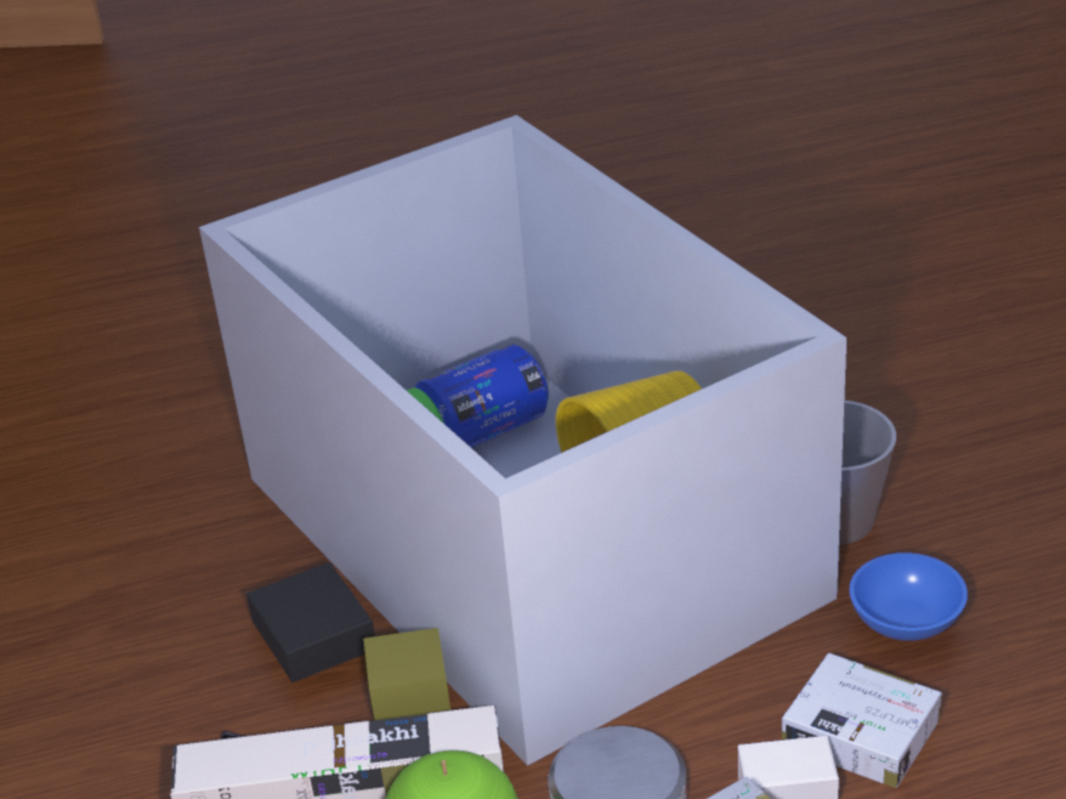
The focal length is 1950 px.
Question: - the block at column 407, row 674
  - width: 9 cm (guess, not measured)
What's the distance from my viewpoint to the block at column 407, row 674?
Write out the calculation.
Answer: Real span ~ 4.8 cm
Edge pixels: (368, 680), (443, 669)
Span in pixels = sqrt((443 - 368)**2 + (680 - 669)**2) = 76 px
Depth = focal length * real span / span in pixels = 1950 * 4.8 / 76 = 123.2 cm
